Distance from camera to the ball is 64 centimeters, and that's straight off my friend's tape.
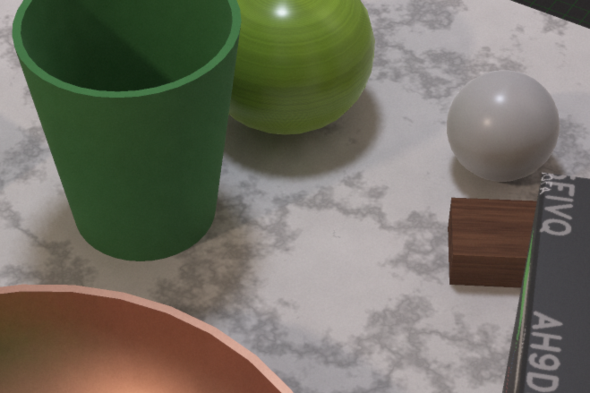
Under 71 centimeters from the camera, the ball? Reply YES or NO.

YES

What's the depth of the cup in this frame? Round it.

58 centimeters

